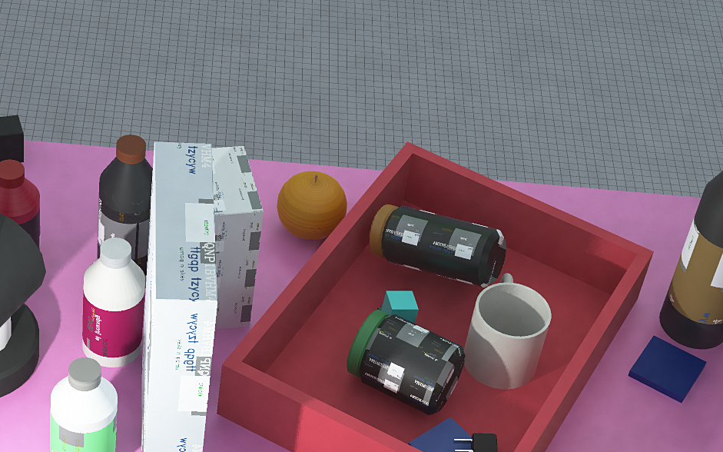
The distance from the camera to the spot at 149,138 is 2.99 meters.
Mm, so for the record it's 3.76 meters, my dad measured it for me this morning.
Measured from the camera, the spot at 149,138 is 3.76 meters away.
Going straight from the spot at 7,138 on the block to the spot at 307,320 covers 0.5 meters.
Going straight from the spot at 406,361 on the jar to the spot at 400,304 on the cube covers 0.12 meters.
